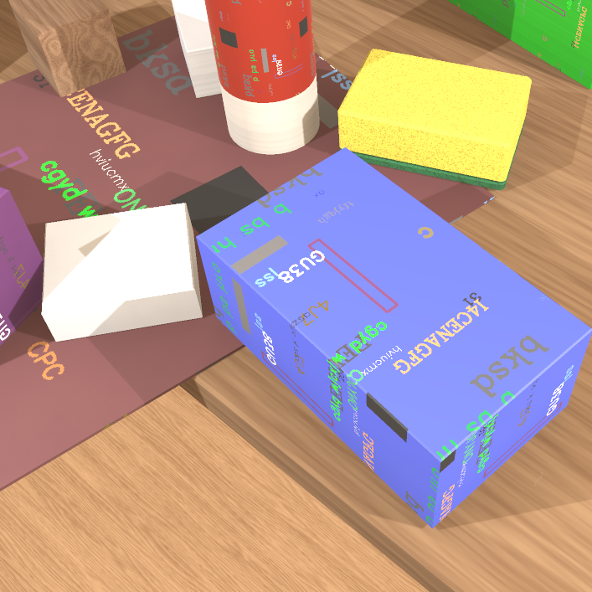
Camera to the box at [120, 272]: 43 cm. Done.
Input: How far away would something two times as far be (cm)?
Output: 86
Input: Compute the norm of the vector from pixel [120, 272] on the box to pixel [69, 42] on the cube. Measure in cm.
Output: 20.1
